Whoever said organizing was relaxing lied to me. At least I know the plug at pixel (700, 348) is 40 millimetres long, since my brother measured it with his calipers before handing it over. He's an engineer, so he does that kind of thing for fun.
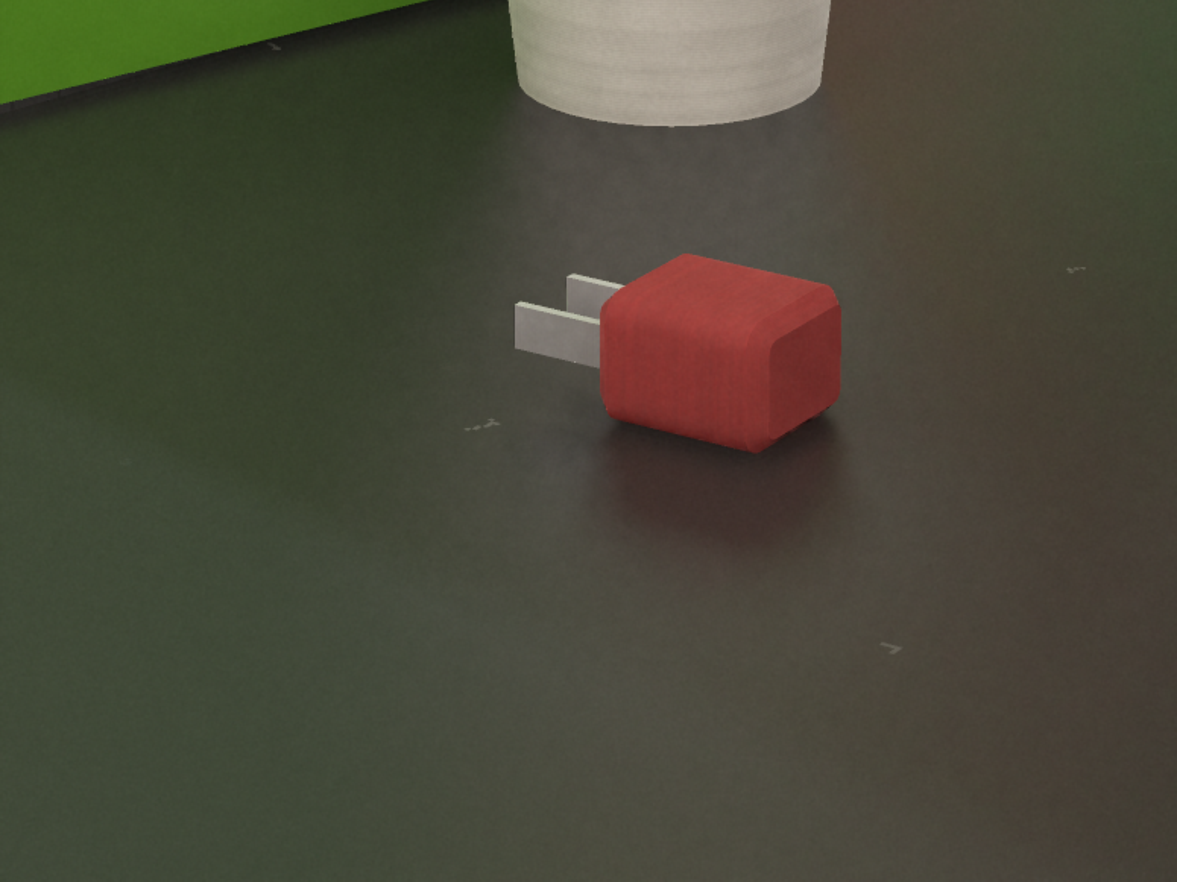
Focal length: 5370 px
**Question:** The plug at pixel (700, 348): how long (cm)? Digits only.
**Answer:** 4

